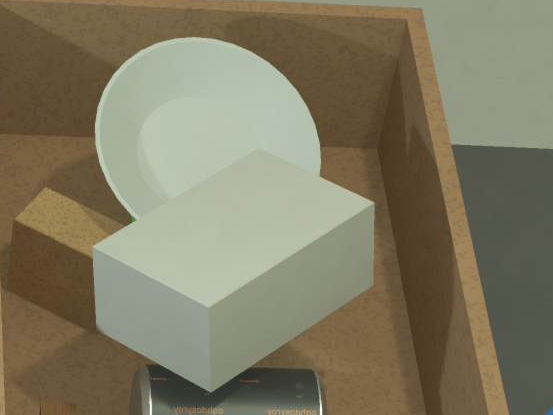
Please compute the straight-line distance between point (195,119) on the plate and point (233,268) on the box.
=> About 0.7 feet.
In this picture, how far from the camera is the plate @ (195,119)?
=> About 5.8 feet.
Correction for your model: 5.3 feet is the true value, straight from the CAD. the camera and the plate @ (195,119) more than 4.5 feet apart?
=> Yes.
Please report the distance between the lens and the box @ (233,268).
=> About 4.8 feet.
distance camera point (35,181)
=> About 5.5 feet.
